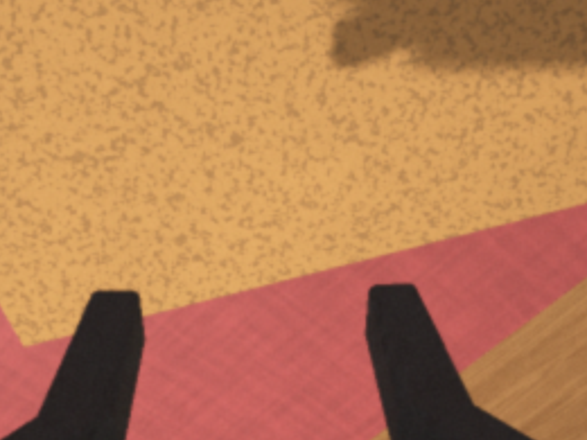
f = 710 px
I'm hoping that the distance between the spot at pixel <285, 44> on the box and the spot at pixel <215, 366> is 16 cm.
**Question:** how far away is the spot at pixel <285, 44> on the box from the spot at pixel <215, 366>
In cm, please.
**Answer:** 19 cm

